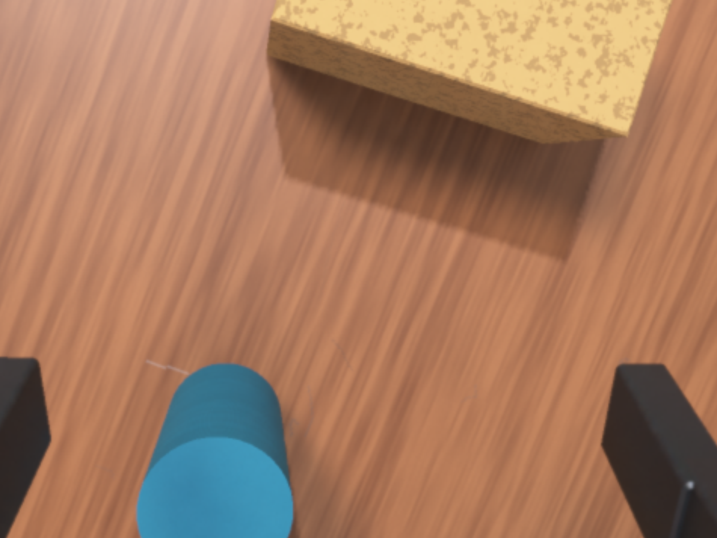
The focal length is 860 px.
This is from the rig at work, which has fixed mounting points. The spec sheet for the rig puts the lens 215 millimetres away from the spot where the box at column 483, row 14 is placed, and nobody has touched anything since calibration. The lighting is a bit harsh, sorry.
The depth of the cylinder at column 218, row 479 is 206 millimetres.
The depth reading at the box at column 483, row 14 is 215 millimetres.
